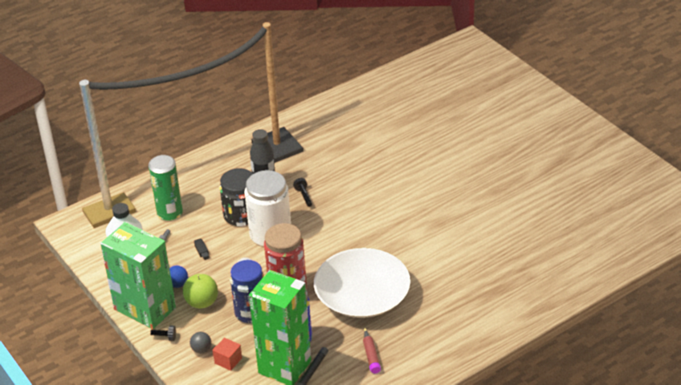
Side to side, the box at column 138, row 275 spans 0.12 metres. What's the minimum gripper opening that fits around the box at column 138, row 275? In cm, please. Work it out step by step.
Physical size ≈ 12.0 cm (as stated)
There's nothing to calculate: the width is 12.0 cm.
